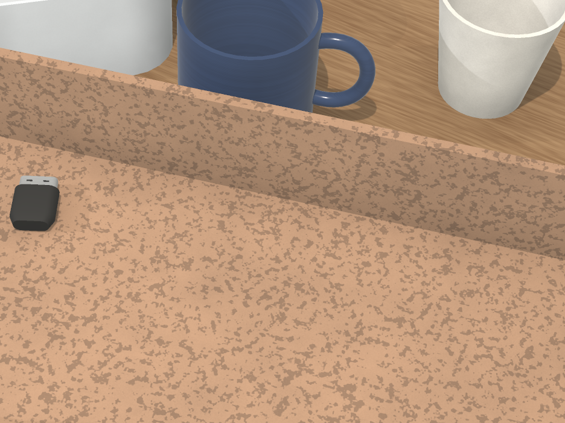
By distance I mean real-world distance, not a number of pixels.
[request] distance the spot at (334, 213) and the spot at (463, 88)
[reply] 12.7 centimeters.
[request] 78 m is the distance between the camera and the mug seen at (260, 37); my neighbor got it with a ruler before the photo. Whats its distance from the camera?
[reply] Roughly 77.8 centimeters. The 78 m figure must have the wrong number or unit.
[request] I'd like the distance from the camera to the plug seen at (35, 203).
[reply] 69.2 centimeters.
